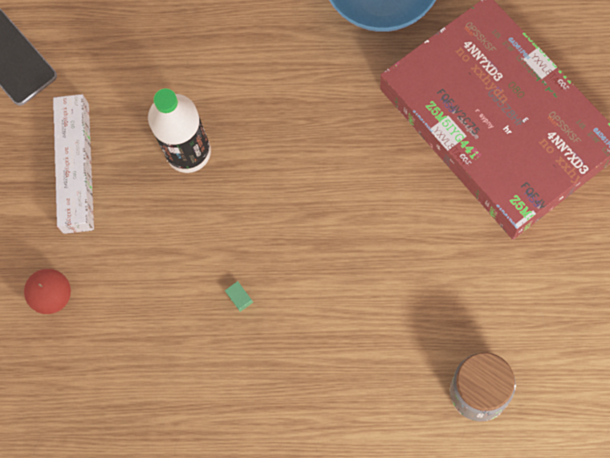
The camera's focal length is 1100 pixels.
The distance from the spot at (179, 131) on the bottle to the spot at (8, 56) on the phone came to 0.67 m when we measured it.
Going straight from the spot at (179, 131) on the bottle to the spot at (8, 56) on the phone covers 0.67 m.
